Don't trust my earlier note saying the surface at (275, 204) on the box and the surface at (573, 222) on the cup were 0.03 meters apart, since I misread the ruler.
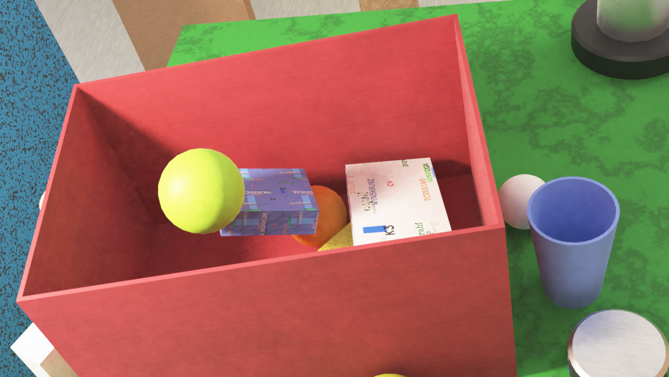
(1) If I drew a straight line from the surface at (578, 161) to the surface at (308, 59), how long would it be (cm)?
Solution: ~32.8cm.
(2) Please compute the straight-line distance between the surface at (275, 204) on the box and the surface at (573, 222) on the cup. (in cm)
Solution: ~28.4cm.
